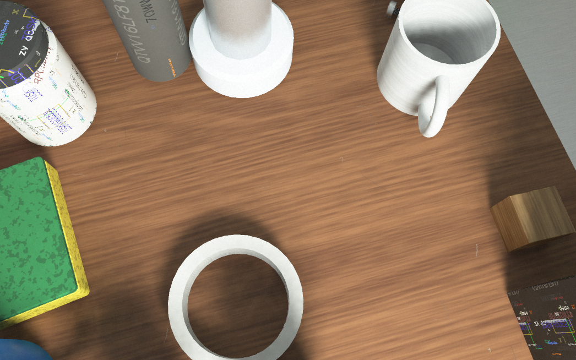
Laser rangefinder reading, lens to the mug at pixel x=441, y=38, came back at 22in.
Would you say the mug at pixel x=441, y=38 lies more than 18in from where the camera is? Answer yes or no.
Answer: yes
